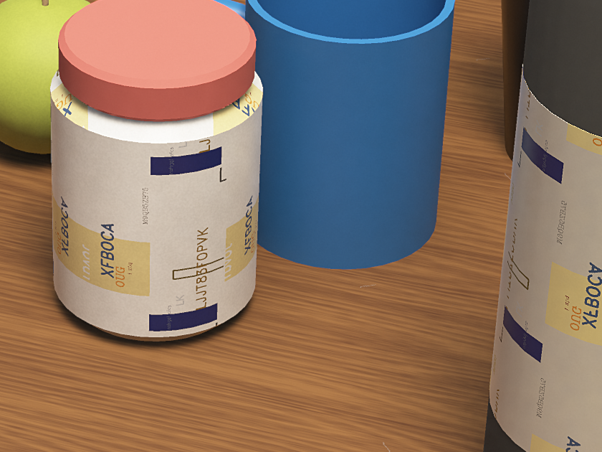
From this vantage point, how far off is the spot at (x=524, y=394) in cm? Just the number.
69.2
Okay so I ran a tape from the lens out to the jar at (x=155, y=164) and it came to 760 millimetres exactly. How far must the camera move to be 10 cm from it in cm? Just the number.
66
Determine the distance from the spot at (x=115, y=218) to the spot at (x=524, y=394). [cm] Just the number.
15.6
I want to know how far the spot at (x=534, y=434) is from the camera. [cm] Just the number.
69.3
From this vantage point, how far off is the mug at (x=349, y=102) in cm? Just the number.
80.8
